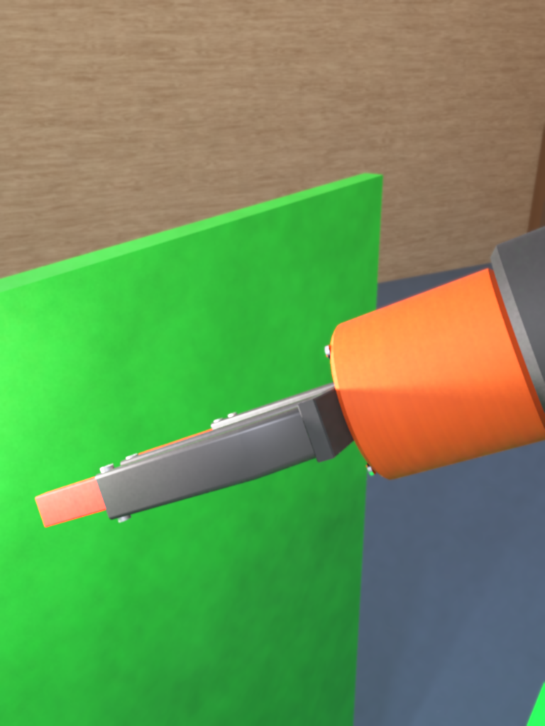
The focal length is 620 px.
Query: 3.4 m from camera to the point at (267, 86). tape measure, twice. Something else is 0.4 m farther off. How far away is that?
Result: 3.8 m.
